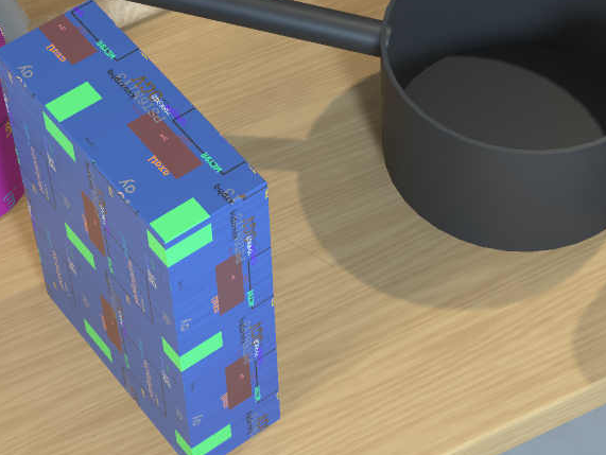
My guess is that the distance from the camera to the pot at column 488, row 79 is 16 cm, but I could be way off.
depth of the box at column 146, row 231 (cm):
85.9
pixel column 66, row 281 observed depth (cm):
103.6
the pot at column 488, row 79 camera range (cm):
117.8
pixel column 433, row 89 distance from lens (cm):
117.3
